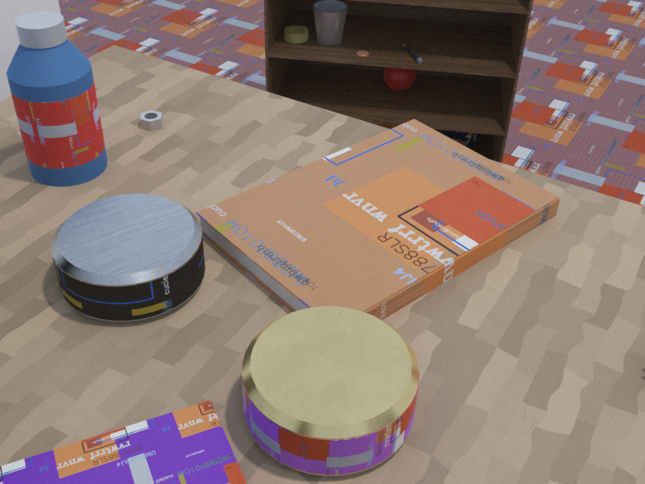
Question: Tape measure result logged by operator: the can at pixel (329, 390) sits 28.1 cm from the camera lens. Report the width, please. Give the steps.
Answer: Distance = 28.1 cm, as given
Edge pixels: (242, 390), (417, 390)
Size in the image = 417 − 242 = 175 px
Focal length ≈ 780 px
Real size = distance × size in the image / focal length = 28.1 × 175 / 780 = 6.3 cm
